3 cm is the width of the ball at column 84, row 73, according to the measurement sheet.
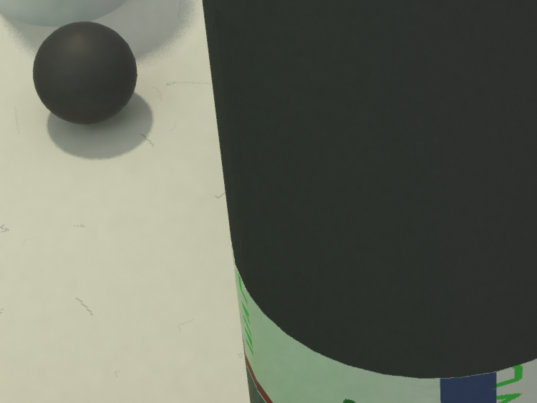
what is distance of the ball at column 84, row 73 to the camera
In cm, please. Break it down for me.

Physical size ≈ 3.0 cm (as stated)
Edge pixels: (48, 36), (121, 109)
Apparent size = √((121 - 48)² + (109 - 36)²) = 103 px
Focal length ≈ 2270 px
Depth = focal length × physical size / apparent size = 2270 × 3.0 / 103 = 66.1 cm
